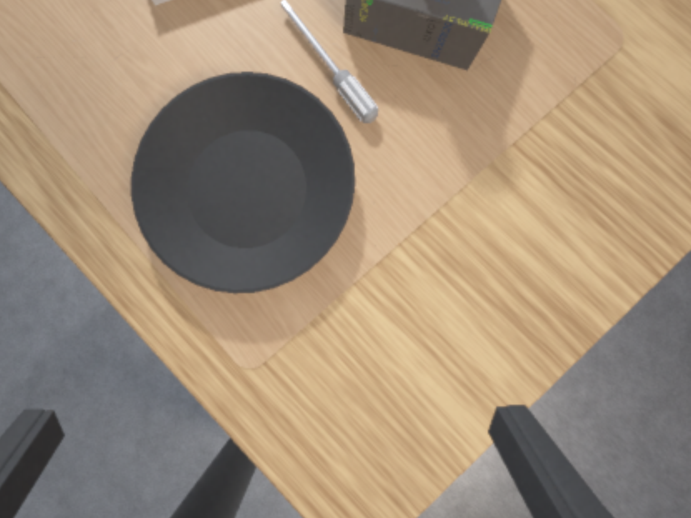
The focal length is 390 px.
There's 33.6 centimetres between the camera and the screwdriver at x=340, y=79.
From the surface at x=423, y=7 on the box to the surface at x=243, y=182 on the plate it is 19 centimetres.
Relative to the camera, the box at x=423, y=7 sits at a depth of 31.5 centimetres.
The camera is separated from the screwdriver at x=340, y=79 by 33.6 centimetres.
